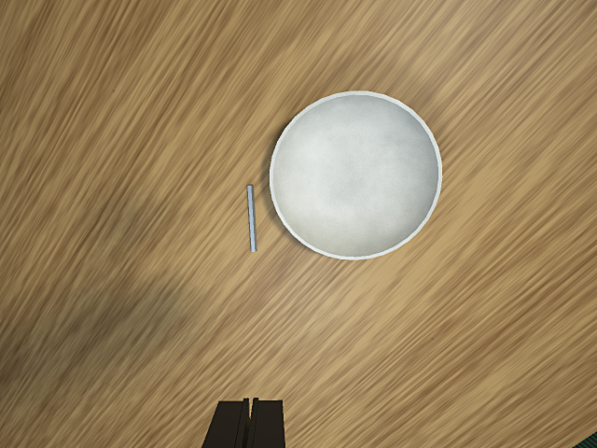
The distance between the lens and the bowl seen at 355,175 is 0.346m.
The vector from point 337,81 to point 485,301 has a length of 0.255m.
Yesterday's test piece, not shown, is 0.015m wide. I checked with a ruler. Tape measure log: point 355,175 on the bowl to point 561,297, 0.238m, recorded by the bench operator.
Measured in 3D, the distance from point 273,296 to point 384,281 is 0.116m.
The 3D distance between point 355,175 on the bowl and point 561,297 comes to 0.238m.
